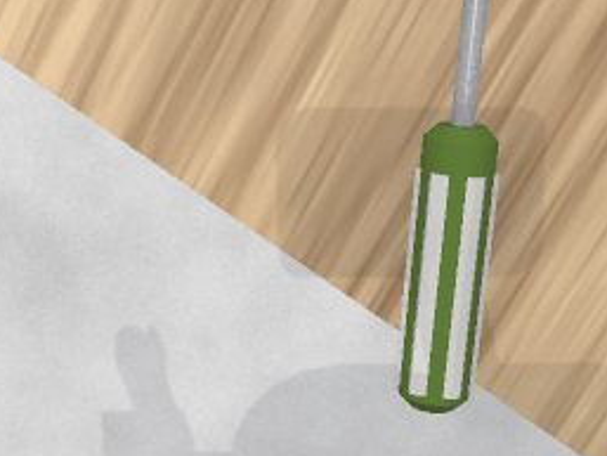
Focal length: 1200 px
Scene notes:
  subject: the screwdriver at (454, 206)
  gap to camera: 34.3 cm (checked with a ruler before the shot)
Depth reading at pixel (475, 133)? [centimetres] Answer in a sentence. The camera is 34.2 centimeters from pixel (475, 133).
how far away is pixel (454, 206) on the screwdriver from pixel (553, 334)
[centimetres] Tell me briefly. 6.3 centimeters
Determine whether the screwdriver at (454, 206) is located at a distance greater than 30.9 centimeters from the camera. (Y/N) Y
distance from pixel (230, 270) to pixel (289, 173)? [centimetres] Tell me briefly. Straight line: 3.5 centimeters.
